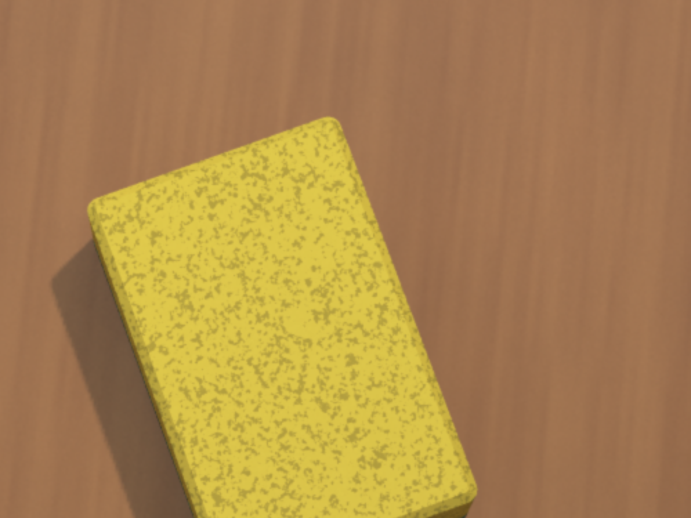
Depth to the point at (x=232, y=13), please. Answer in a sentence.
The distance between the lens and the point at (x=232, y=13) is 88.1 cm.

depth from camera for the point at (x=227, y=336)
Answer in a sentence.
Relative to the camera, the point at (x=227, y=336) sits at a depth of 83 cm.

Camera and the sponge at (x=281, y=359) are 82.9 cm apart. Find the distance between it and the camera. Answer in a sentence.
The range from the camera to the sponge at (x=281, y=359) is 82.9 cm.

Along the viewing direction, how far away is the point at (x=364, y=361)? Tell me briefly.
The point at (x=364, y=361) sits 82.9 cm from the camera.

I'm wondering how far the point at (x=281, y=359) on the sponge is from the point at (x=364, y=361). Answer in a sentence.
The distance from the point at (x=281, y=359) on the sponge to the point at (x=364, y=361) is 1.8 cm.

